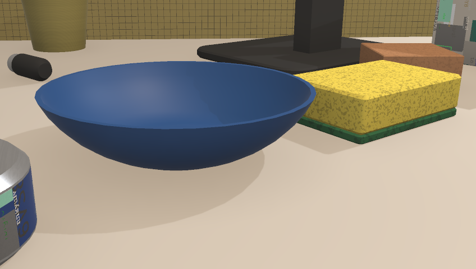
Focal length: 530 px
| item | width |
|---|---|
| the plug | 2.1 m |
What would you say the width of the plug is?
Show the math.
2.1 m can't be right, so I'll go by the picture.
Distance ≈ 49.0 cm
Edge pixels: (27, 77), (32, 55)
Size in the image = √((32 - 27)² + (77 - 55)²) = 23 px
Real size = distance · size in the image / focal length = 49.0 · 23 / 530 = 2.1 cm
